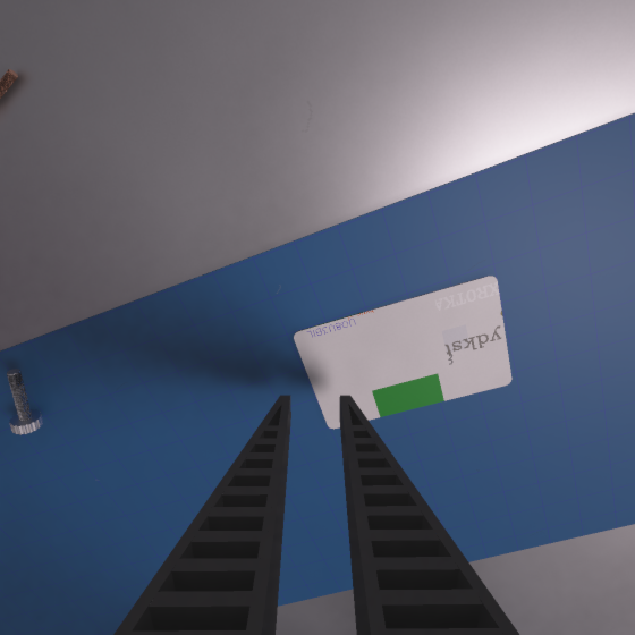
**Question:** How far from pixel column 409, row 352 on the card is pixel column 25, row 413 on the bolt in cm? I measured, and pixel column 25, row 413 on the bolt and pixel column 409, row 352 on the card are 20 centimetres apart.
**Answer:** 20

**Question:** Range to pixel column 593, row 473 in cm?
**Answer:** 23.1

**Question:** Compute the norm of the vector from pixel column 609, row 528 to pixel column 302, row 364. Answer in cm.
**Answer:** 22.5

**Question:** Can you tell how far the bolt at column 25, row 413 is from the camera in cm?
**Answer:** 20.6

